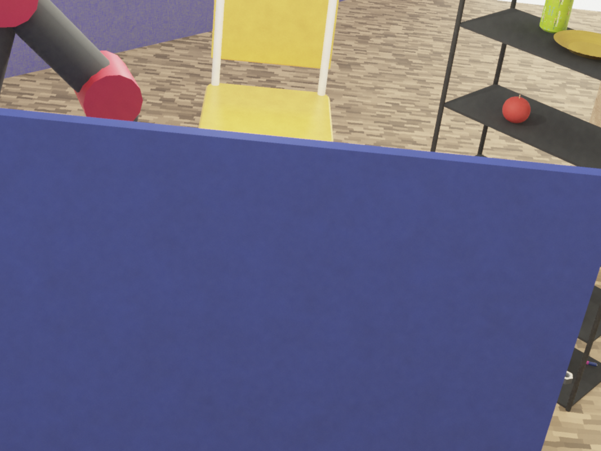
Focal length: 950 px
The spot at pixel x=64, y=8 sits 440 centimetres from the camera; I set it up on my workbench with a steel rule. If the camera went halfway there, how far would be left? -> Going by the figure you gave, it's 220 centimetres.
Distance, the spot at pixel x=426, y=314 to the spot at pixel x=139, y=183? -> Straight line: 43 centimetres.
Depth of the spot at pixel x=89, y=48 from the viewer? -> That's 161 centimetres.
